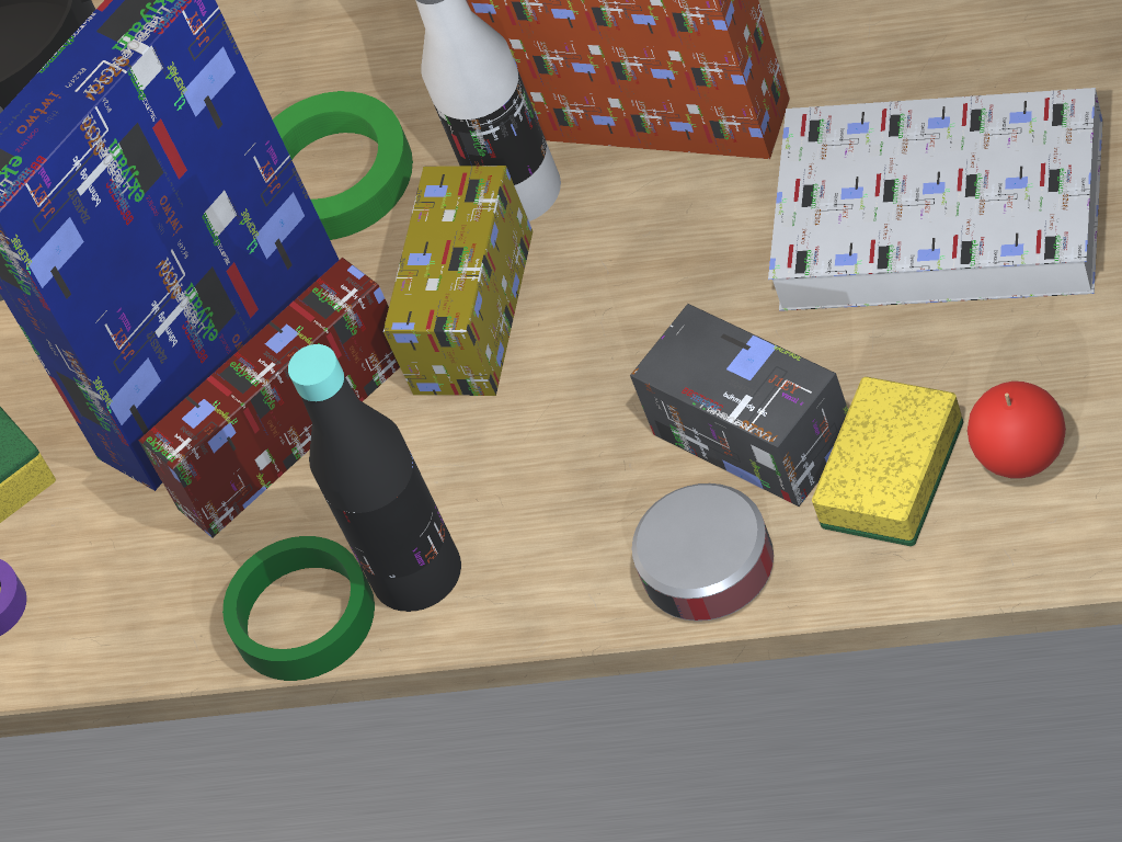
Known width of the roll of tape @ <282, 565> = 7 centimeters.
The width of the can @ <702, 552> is 6 centimeters.
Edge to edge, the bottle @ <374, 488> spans 4 centimeters.
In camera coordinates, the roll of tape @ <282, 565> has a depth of 202 centimeters.
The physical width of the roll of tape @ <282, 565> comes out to 7 centimeters.
